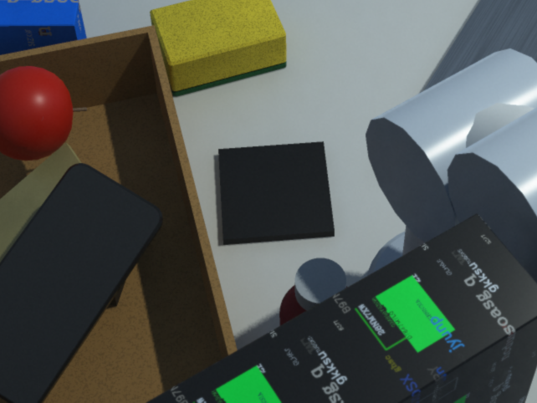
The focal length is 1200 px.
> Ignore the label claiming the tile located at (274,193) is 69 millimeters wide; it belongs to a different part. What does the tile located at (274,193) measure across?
79 millimeters
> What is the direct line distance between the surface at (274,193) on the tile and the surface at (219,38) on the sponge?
133 millimeters
